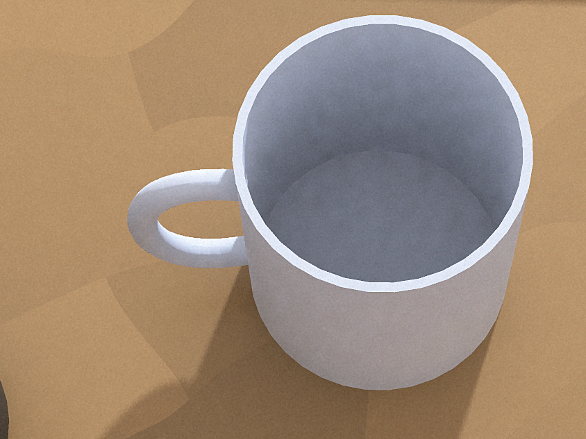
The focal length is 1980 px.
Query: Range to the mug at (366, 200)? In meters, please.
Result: 0.699 meters
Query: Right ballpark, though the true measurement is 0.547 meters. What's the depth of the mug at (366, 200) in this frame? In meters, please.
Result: 0.547 meters
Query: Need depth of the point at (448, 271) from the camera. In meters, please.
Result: 0.455 meters
